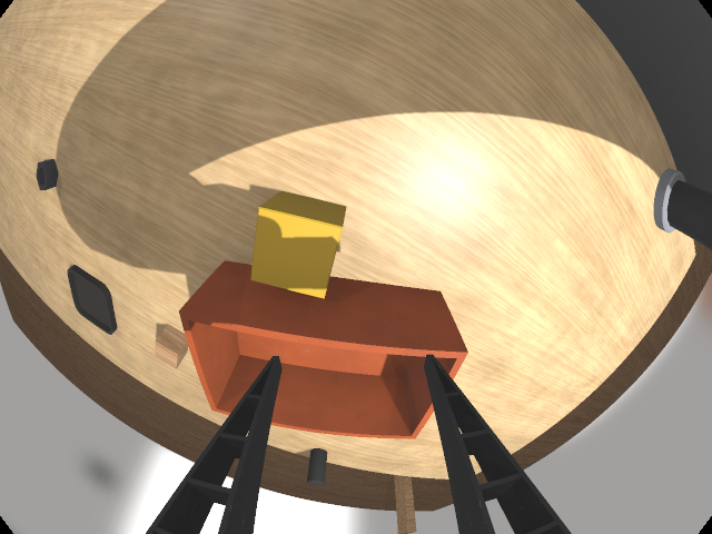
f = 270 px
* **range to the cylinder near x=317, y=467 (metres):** 0.367
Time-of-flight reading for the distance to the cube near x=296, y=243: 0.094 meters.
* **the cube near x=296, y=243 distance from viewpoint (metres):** 0.094
